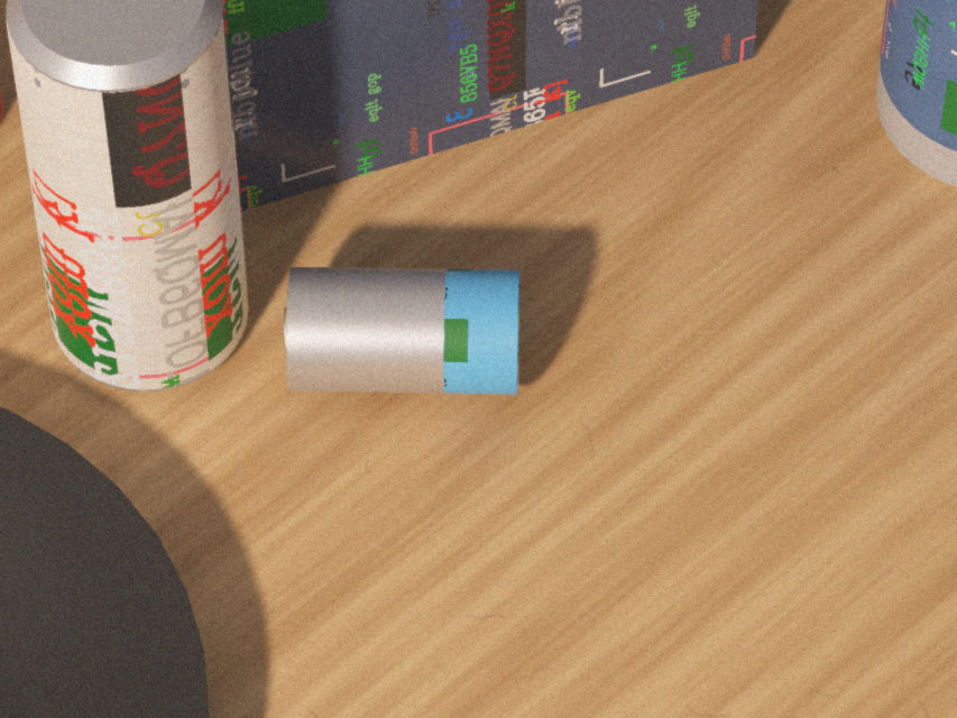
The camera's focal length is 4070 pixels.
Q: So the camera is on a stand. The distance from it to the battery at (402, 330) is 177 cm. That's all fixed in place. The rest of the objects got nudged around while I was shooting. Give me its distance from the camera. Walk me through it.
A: Depth ≈ 177.0 cm (from the question)
There's nothing to calculate: the depth is 177.0 cm.
